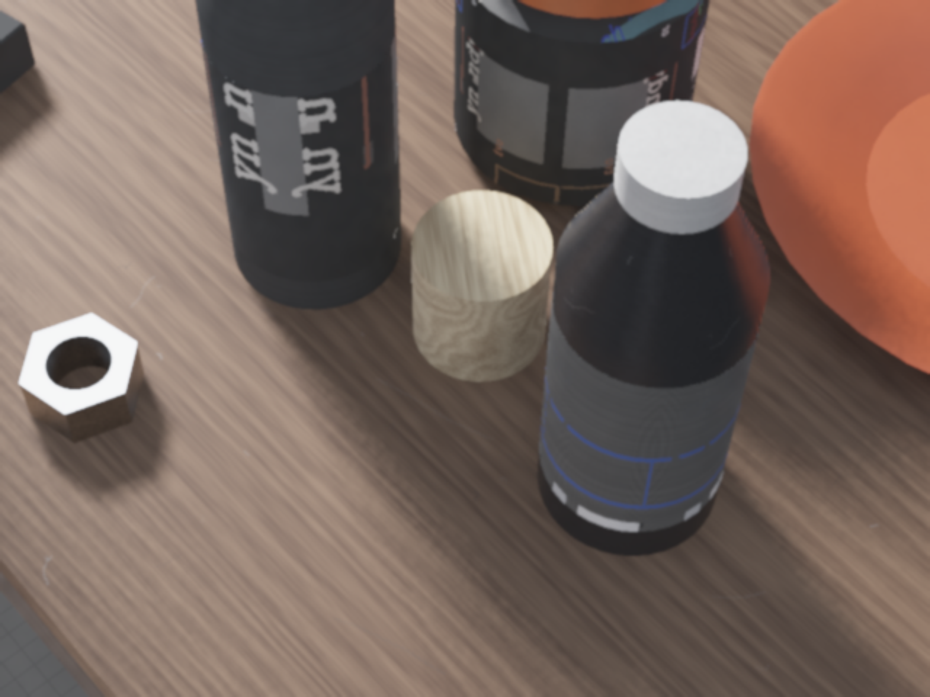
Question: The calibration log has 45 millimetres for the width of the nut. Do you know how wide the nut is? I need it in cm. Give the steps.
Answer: Actual size = 4.5 cm (your figure)
No estimate is needed, so the answer is 4.5 cm.
